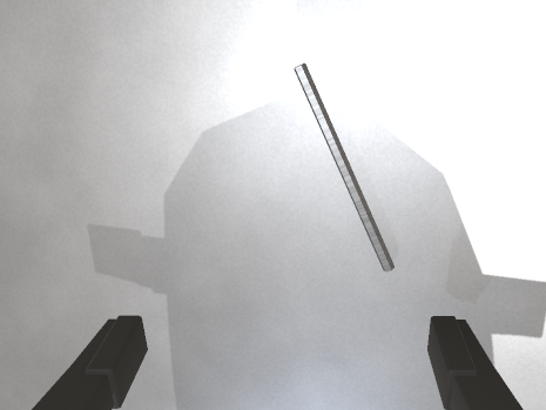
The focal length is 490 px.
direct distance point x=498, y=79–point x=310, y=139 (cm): 4.9
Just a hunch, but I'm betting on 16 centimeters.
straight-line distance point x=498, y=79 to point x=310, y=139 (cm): 4.9
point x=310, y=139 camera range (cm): 13.2
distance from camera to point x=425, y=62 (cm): 11.7
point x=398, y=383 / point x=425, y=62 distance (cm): 9.5
